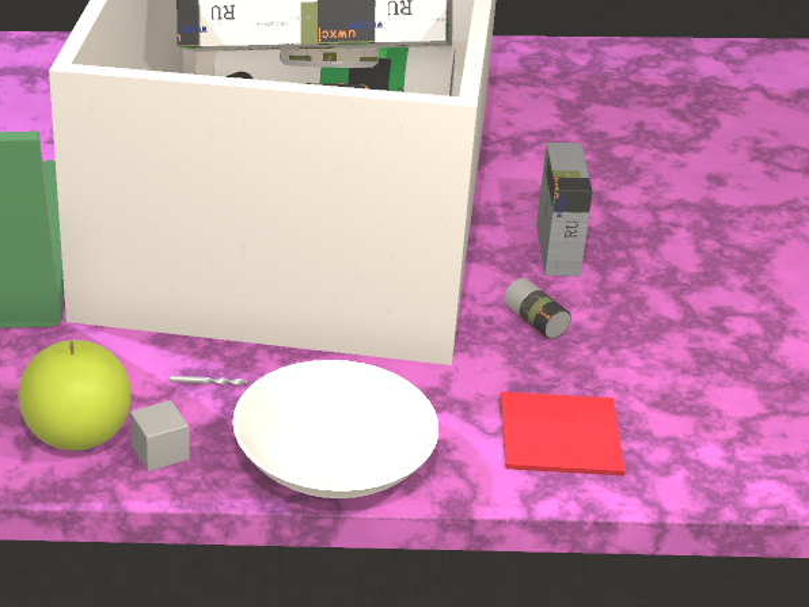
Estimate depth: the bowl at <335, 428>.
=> About 1206 mm.
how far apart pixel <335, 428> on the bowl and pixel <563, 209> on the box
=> About 278 mm.
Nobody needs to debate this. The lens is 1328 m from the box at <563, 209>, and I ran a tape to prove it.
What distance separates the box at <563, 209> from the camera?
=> About 1328 mm, going by the photo. Is 1328 m a typo?
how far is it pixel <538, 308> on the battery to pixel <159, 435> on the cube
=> About 326 mm.
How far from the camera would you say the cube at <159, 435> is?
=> About 1162 mm.
